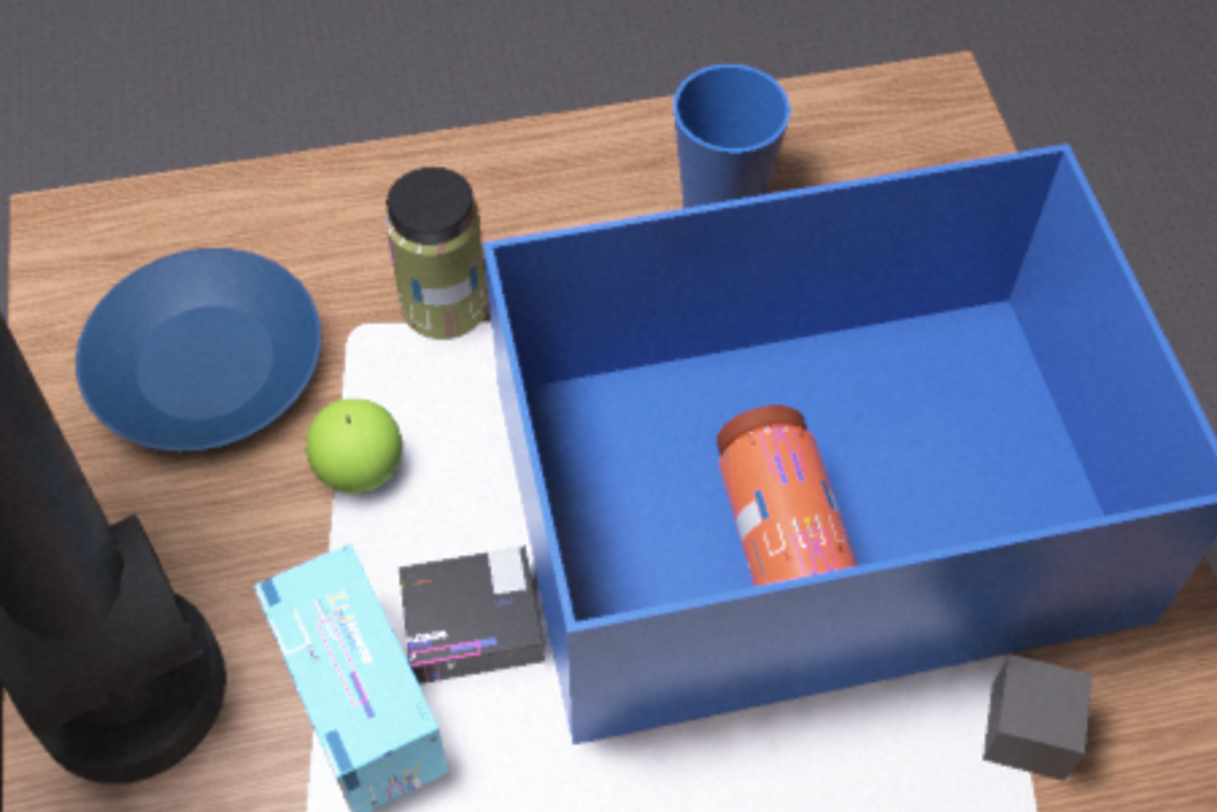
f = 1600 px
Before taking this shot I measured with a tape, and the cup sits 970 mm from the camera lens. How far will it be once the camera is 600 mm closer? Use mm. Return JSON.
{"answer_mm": 370}

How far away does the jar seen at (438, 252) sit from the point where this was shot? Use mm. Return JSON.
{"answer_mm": 866}

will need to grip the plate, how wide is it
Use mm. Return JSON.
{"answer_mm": 139}

